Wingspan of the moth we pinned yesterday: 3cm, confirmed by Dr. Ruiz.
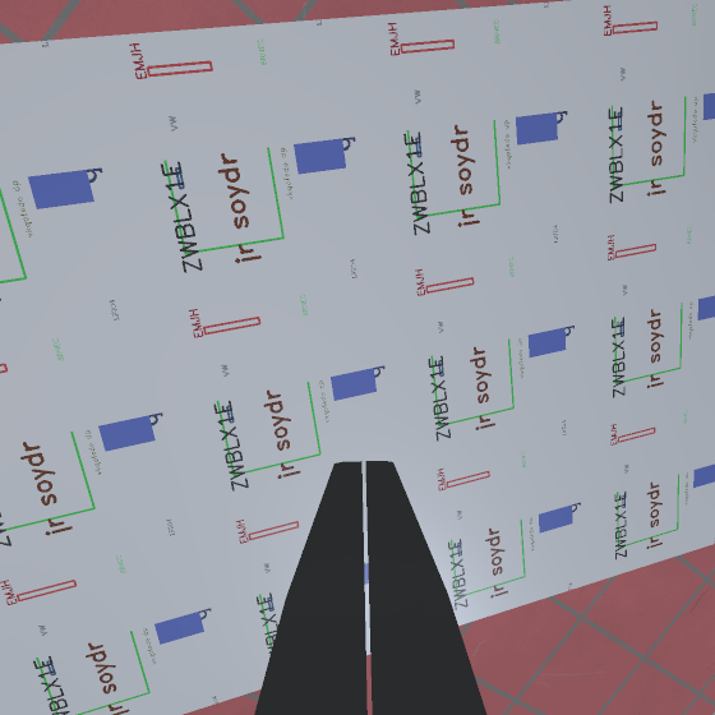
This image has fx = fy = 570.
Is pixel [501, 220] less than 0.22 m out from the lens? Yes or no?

yes

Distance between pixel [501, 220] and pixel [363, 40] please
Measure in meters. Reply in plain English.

A string stretched from pixel [501, 220] to pixel [363, 40] would measure 0.068 m.

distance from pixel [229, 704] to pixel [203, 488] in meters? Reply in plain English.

Straight-line distance, pixel [229, 704] to pixel [203, 488]: 0.084 m.

